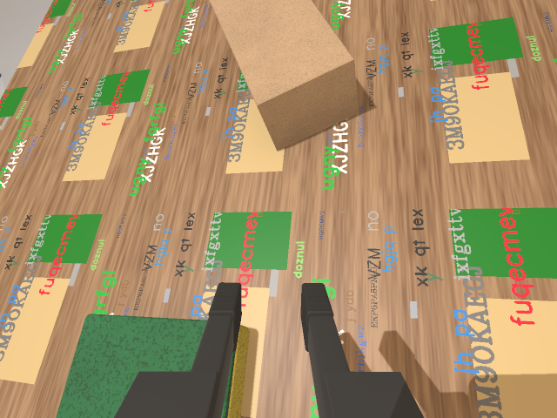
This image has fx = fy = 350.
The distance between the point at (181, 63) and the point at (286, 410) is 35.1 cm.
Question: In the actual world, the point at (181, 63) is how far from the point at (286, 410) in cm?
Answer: 35.1 cm

